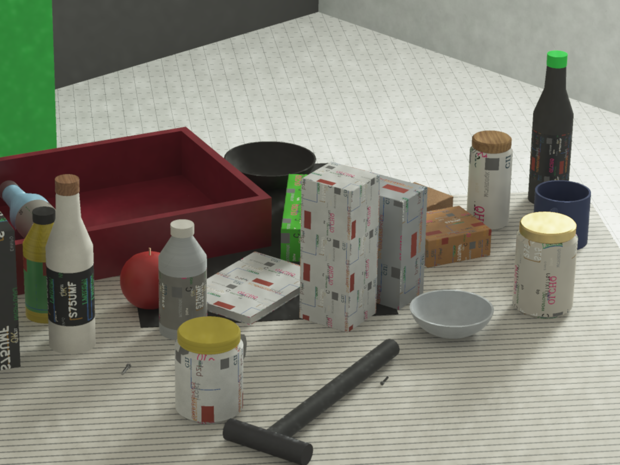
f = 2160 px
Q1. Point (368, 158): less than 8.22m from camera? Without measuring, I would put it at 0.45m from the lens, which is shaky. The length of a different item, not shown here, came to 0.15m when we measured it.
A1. Yep

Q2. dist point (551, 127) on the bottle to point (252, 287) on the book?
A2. 0.55m

